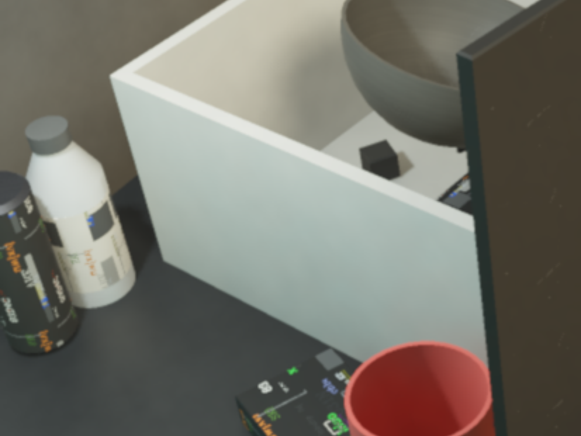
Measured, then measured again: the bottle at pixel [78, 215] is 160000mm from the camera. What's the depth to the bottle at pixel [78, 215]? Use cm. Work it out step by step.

160000mm can't be right, so I'll go by the picture.
Actual size ≈ 15.1 cm
Endpoints: (43, 117), (111, 301)
Size in the image = sqrt((111 - 43)^2 + (301 - 117)^2) = 196 px
Focal length ≈ 1450 px
Distance = focal length * actual size / size in the image = 1450 * 15.1 / 196 = 111.7 cm
